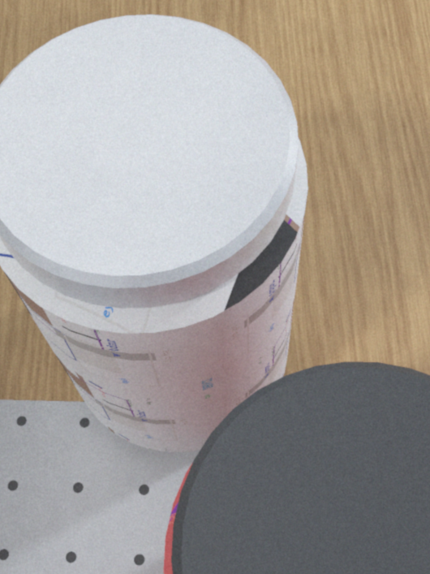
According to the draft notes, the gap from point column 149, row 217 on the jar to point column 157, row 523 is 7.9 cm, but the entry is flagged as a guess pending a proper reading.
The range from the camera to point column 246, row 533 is 14.9 cm.
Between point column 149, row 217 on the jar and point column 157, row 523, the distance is 15 cm.
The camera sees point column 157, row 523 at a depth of 29.2 cm.
